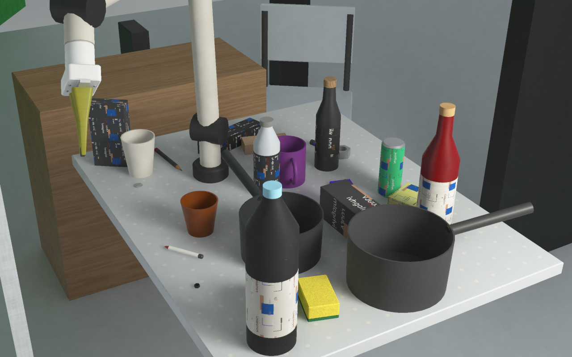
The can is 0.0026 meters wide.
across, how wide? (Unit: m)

About 0.05 meters, going by the photo. Is 0.0026 meters a typo?

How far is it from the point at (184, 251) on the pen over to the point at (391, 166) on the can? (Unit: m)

About 0.51 meters.

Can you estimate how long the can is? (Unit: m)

About 0.13 meters.

